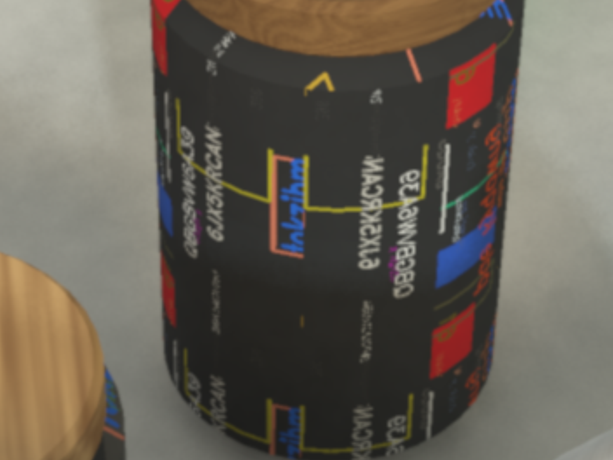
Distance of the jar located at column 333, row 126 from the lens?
55.2 cm
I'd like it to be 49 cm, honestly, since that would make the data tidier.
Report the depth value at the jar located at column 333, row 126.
55.2 cm
